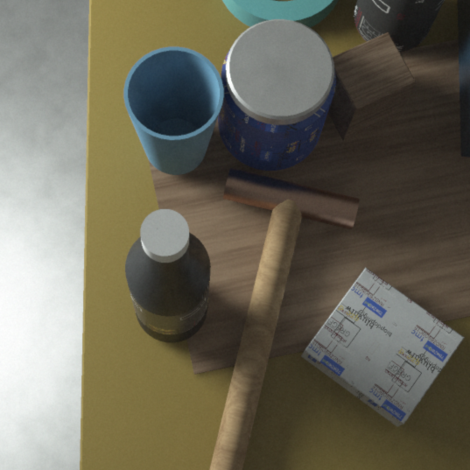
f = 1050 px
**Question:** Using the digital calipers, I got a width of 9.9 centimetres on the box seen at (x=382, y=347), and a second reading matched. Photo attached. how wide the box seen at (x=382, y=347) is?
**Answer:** 9.9 centimetres

